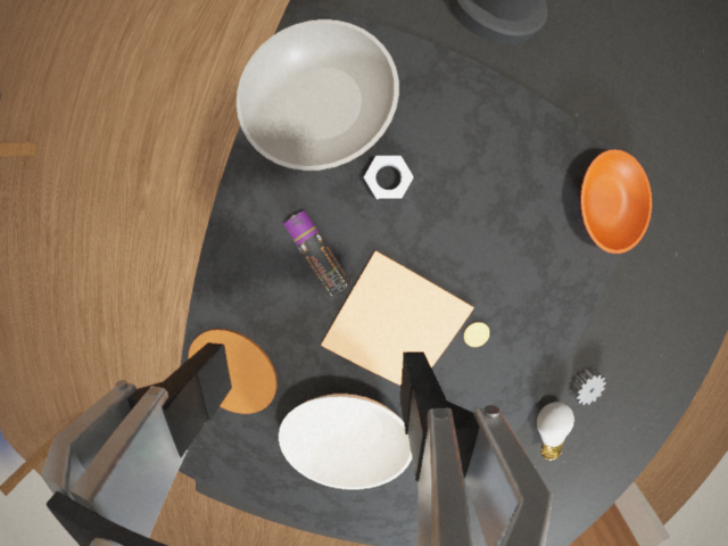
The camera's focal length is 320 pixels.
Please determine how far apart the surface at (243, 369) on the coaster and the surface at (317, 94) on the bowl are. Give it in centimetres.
26.4

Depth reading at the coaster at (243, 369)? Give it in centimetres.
29.8

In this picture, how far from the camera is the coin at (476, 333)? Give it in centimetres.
27.6

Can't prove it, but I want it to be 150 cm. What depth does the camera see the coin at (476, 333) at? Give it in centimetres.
27.6

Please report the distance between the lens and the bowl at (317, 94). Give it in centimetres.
23.1

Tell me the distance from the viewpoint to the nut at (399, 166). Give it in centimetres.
23.1

